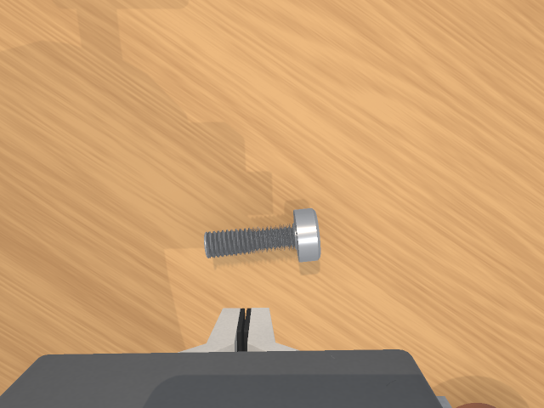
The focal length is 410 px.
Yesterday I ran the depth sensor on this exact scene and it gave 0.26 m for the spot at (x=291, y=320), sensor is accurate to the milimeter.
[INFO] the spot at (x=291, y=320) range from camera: 0.26 m
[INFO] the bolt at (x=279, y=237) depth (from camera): 0.233 m
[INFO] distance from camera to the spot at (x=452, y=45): 0.242 m
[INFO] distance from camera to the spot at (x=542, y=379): 0.266 m
